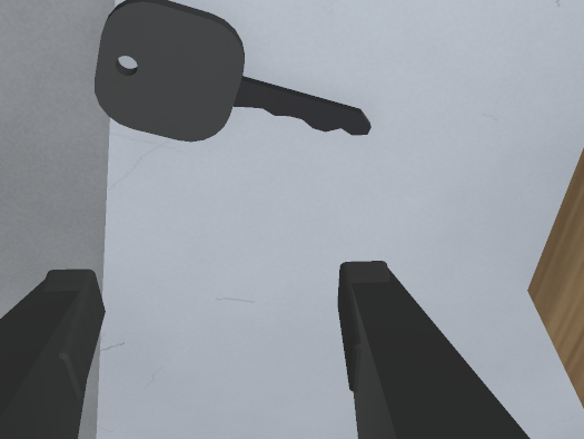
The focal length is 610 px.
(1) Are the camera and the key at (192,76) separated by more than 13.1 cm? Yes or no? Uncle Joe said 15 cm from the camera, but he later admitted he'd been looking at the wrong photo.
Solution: no
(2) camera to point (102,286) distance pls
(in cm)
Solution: 15.2 cm
